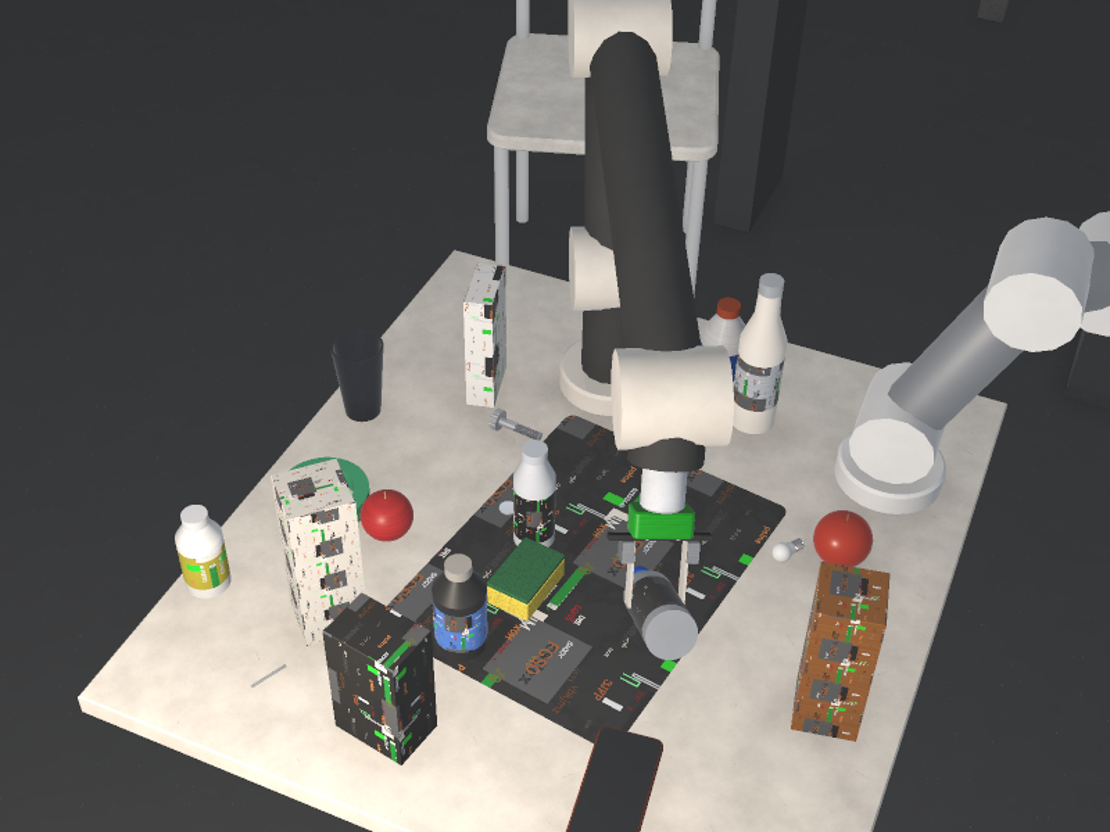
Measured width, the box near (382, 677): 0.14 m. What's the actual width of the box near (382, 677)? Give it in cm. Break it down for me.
True size: about 14.0 cm (given)
There's nothing to calculate: the width is 14.0 cm.
